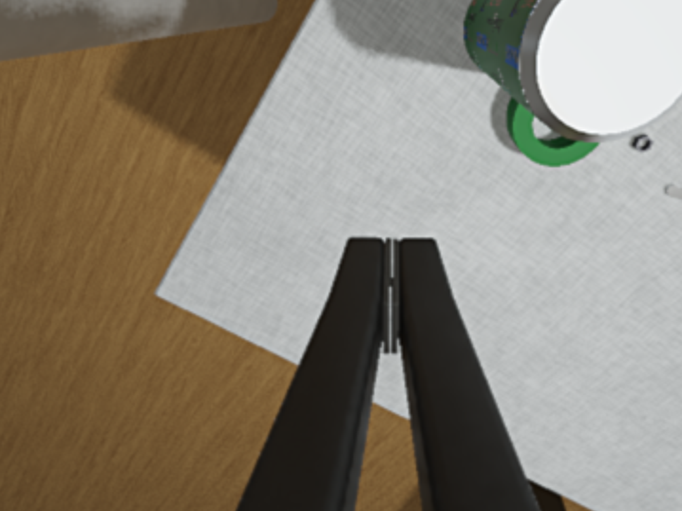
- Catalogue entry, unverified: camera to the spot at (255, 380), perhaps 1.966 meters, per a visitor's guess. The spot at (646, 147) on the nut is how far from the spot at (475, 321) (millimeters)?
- About 170 mm
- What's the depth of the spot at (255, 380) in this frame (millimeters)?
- About 1665 mm
